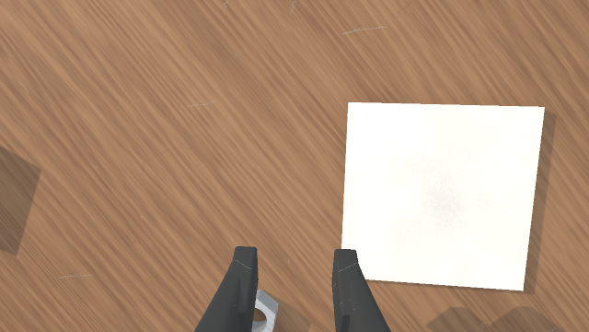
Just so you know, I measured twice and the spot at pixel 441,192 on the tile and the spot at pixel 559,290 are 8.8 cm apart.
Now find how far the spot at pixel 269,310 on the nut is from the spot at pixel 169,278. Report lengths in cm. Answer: 6.8
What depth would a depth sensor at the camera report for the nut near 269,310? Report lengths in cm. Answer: 21.8
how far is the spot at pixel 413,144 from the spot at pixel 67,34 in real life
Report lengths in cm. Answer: 21
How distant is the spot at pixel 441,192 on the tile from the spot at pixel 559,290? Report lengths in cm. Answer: 8.8
